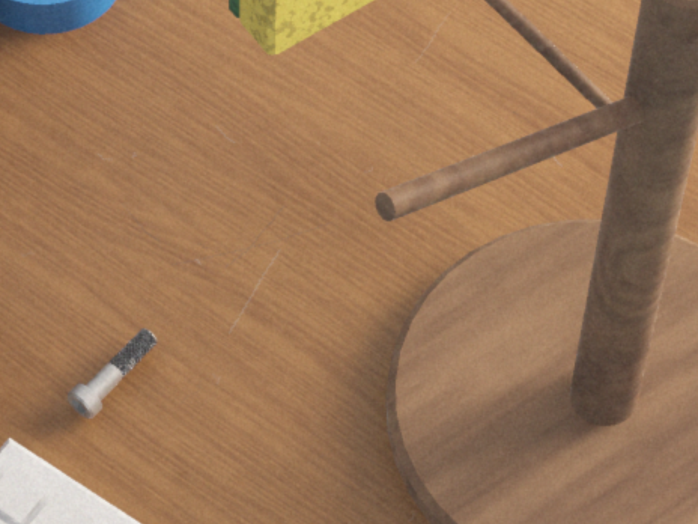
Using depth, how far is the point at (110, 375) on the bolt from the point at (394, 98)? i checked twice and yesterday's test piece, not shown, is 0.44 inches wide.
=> About 6.5 inches apart.
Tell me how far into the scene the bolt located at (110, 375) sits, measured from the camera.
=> Roughly 40.9 inches from the viewpoint.
